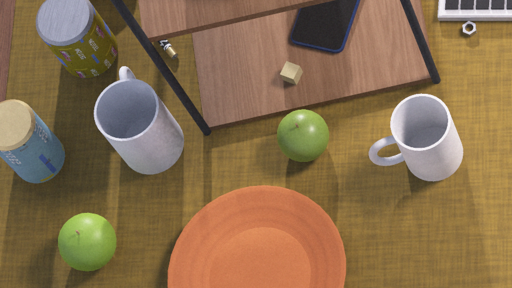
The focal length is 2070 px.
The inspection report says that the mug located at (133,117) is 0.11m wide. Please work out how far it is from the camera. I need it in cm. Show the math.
True span = 11.0 cm (your figure)
Edge pixels: (112, 144), (163, 102)
Span in pixels = sqrt((163 - 112)**2 + (144 - 102)**2) = 66 px
Depth = focal length * true span / span in pixels = 2070 * 11.0 / 66 = 345.0 cm
